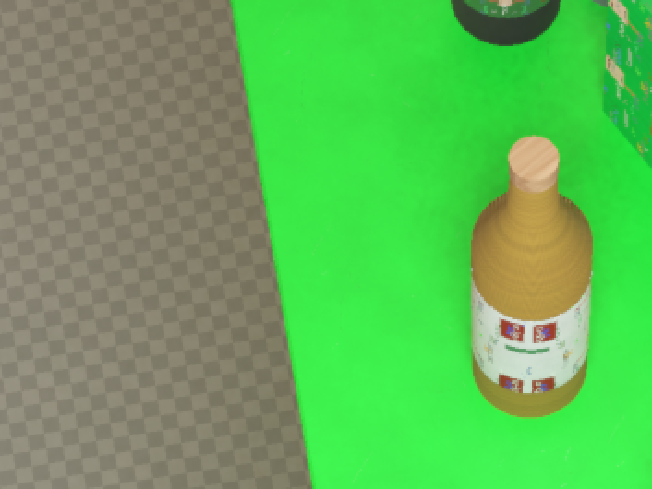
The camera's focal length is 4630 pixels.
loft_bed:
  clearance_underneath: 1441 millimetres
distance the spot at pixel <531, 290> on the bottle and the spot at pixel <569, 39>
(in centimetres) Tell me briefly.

Straight line: 34 centimeters.

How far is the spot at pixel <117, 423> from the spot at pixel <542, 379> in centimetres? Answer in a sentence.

I get 109 centimeters.

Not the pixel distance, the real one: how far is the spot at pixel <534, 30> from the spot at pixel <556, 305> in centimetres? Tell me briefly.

About 32 centimeters.

